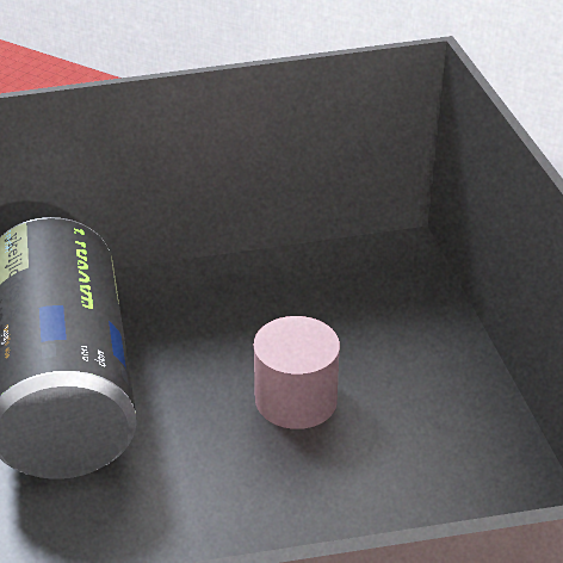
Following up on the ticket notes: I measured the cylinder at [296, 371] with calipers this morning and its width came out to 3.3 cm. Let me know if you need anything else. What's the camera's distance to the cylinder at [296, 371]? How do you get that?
Real size = 3.3 cm (from the question)
Edge pixels: (254, 372), (338, 372)
Size in pixels = 338 - 254 = 84 px
Focal length ≈ 1070 px
Depth = focal length × real size / size in pixels = 1070 × 3.3 / 84 = 42.0 cm
